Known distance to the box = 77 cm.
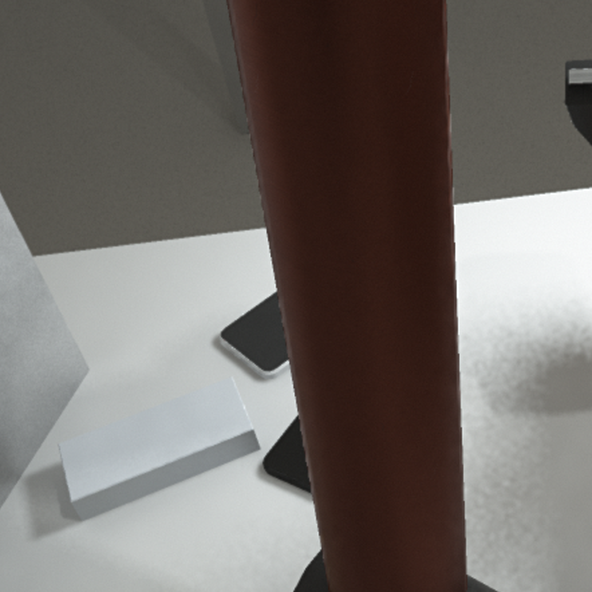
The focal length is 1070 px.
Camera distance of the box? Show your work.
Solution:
Depth ≈ 77.0 cm (from the question)
No estimate is needed, so the answer is 77.0 cm.
